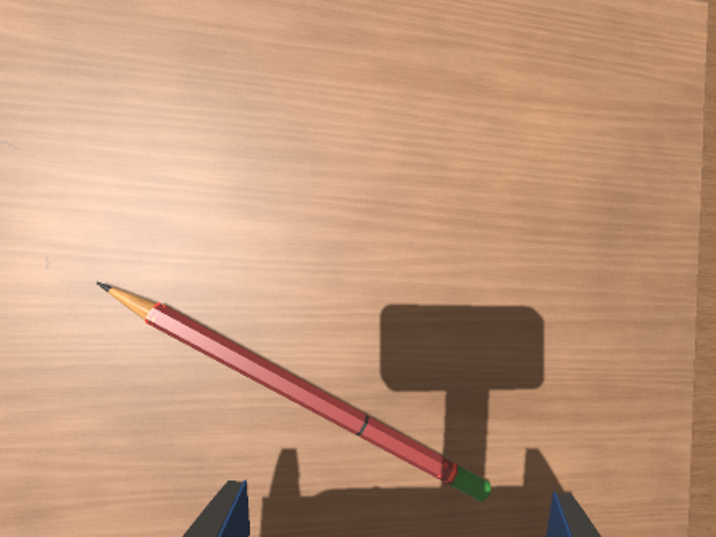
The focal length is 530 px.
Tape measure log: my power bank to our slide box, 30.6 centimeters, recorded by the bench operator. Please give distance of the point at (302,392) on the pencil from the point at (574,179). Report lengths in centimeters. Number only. 12.7
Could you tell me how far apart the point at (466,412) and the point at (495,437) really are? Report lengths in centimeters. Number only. 1.5
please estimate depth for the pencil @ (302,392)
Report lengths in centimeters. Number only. 17.2
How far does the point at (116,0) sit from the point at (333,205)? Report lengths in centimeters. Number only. 9.1
